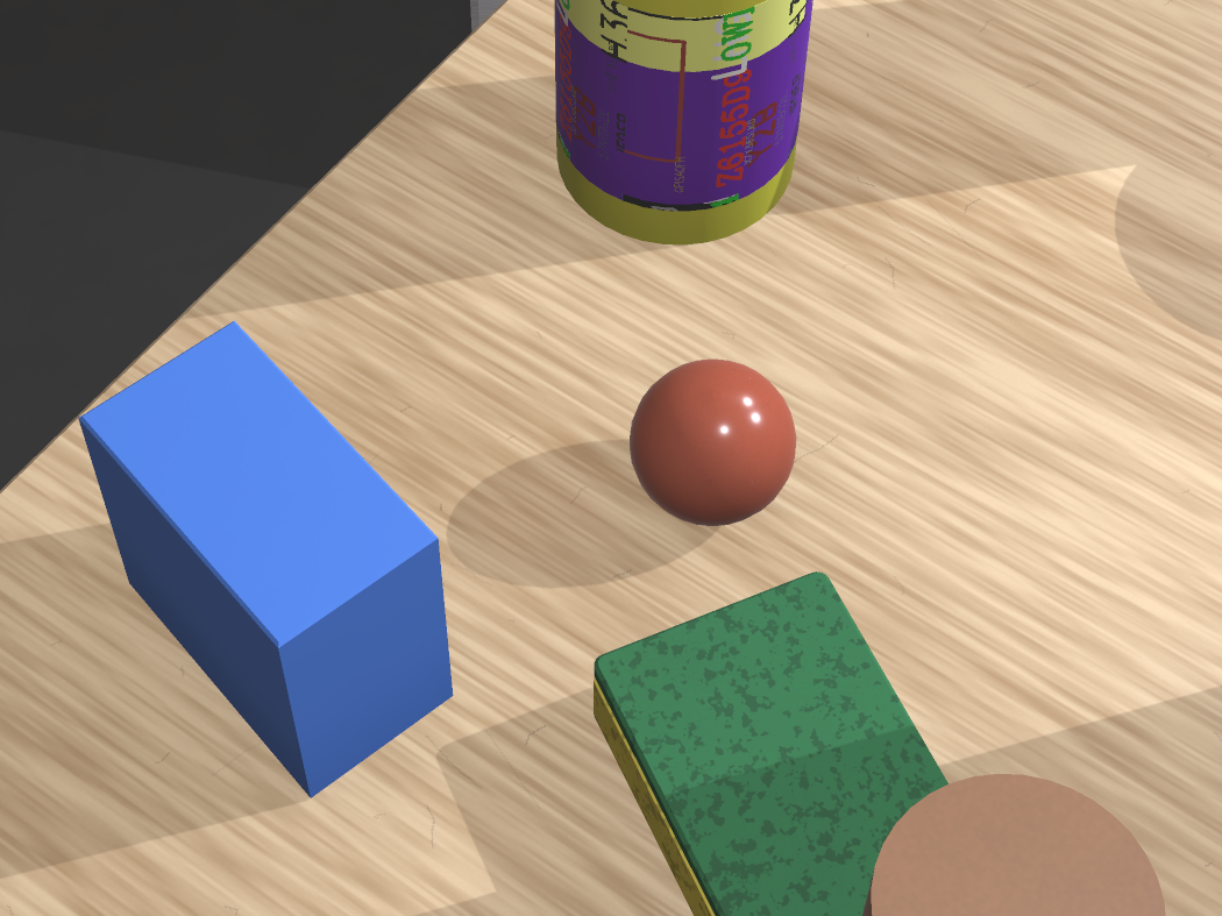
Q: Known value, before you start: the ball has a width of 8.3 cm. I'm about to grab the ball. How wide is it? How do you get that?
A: Physical size ≈ 8.3 cm, as given
Answer: 8.3 cm
